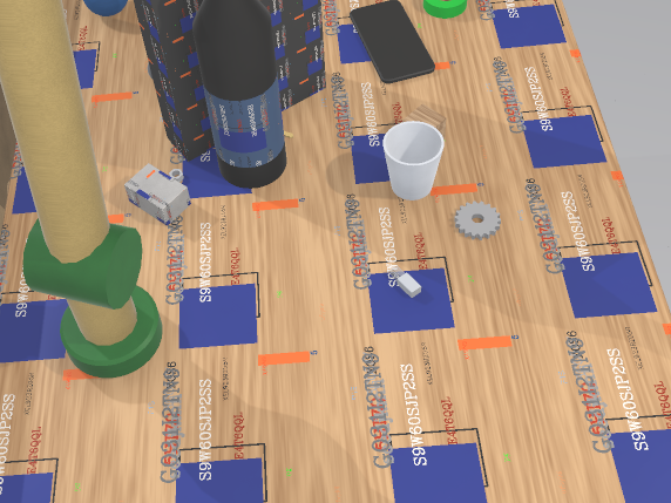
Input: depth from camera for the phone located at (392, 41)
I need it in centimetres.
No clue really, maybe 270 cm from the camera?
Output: Approximately 137.2 cm.
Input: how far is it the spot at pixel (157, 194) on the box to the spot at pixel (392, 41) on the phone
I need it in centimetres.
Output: About 41.3 cm apart.
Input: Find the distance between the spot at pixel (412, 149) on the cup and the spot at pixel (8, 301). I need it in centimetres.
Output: Looks like 52.1 cm.
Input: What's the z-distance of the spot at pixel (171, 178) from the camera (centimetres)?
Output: The depth is 120.2 cm.
